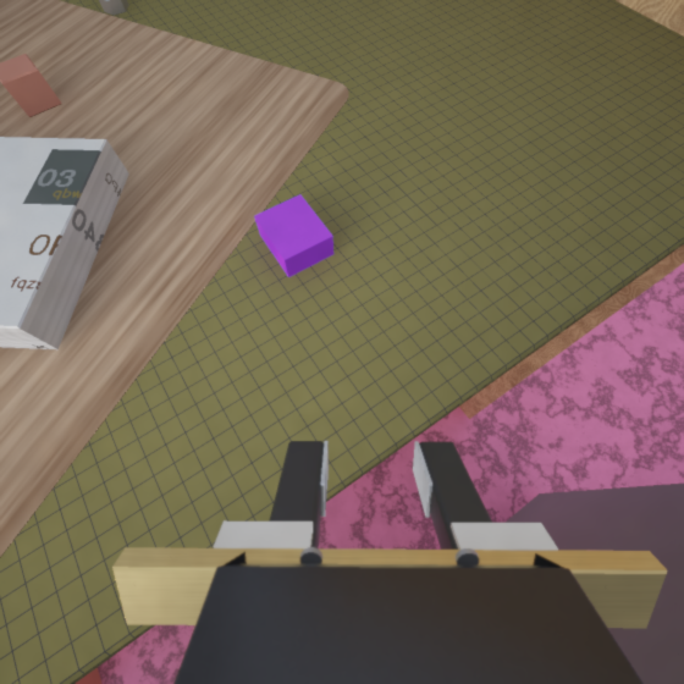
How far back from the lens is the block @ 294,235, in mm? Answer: Around 201 mm.
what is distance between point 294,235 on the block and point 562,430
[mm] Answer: Around 1117 mm.
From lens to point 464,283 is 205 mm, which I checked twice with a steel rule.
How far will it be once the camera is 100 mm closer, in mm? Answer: 105 mm.
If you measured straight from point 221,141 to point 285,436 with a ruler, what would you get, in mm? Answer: Around 210 mm.
